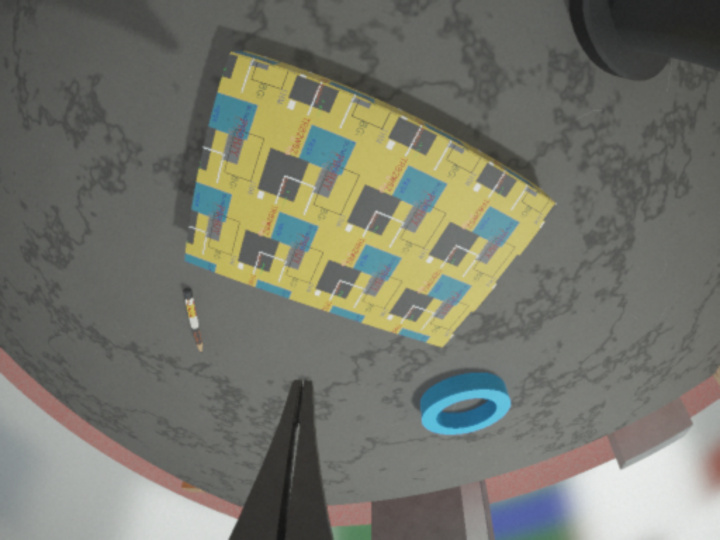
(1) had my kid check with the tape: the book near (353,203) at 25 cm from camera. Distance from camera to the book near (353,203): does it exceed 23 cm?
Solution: yes
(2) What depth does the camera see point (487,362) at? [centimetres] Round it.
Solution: 42 cm
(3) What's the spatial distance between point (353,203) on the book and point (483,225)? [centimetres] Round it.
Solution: 11 cm
